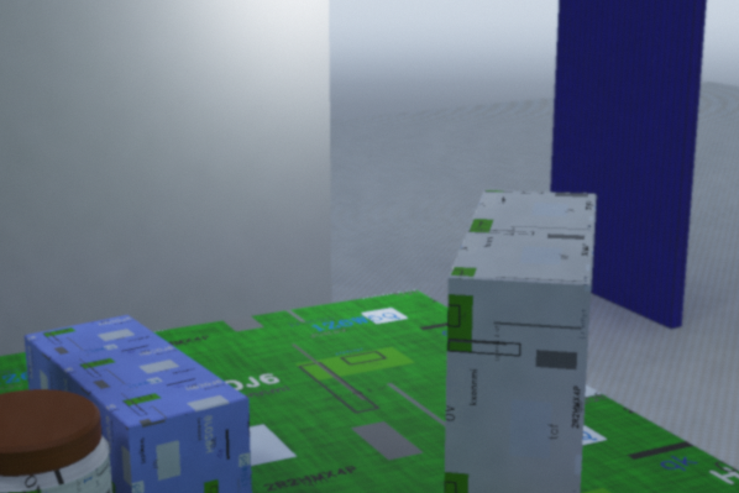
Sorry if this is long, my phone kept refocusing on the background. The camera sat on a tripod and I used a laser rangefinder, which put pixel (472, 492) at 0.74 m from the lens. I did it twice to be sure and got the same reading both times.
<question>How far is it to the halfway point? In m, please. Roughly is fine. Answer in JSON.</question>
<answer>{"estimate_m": 0.37}</answer>
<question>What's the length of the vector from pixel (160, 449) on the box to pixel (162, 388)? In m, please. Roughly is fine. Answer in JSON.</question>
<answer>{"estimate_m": 0.06}</answer>
